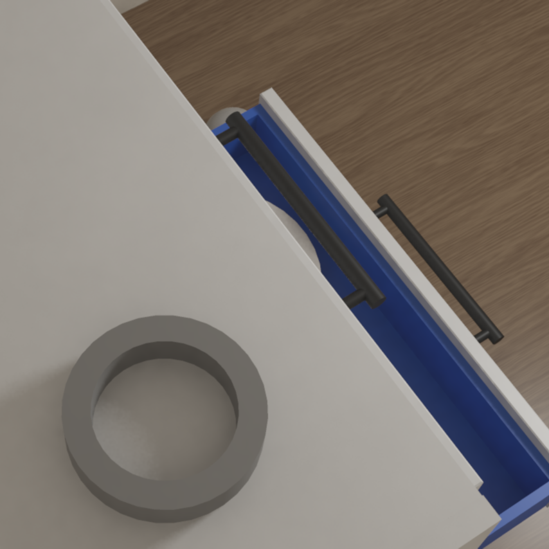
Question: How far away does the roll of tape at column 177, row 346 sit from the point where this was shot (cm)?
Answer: 71.9

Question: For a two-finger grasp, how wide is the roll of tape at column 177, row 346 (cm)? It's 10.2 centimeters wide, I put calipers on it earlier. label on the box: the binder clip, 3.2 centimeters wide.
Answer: 10.2

